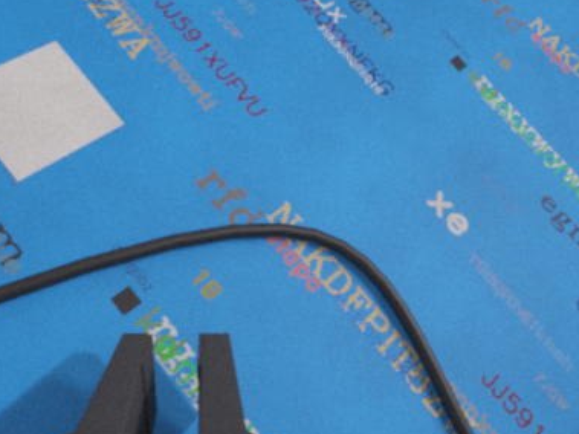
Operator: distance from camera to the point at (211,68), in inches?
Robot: 7.1 in
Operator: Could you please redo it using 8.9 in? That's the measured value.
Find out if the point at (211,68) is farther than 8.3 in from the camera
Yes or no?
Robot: yes
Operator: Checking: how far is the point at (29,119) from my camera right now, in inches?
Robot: 7.2 in
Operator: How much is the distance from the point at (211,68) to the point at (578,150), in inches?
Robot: 8.1 in
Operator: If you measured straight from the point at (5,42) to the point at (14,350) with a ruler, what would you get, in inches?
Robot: 5.1 in
